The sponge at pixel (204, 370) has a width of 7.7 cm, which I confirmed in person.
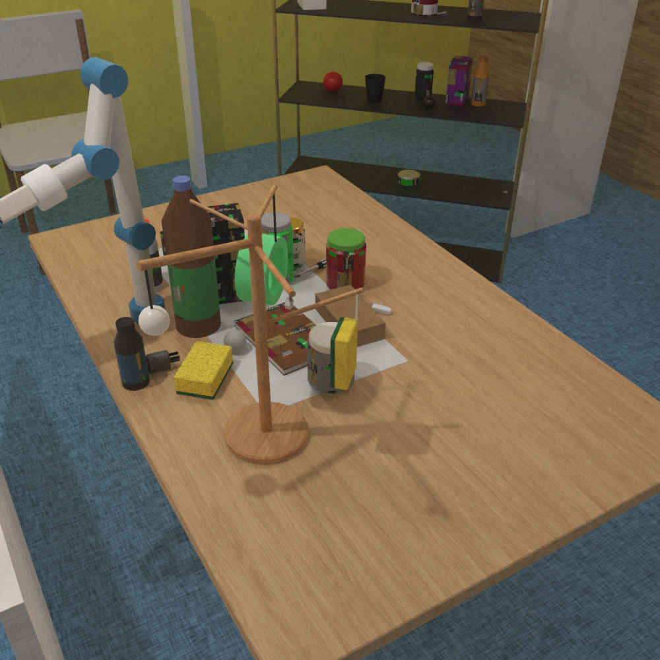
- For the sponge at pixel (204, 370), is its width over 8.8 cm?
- no
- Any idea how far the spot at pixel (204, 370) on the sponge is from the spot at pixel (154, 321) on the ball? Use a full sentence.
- A straight line from the spot at pixel (204, 370) on the sponge to the spot at pixel (154, 321) on the ball would be 35.9 cm long.
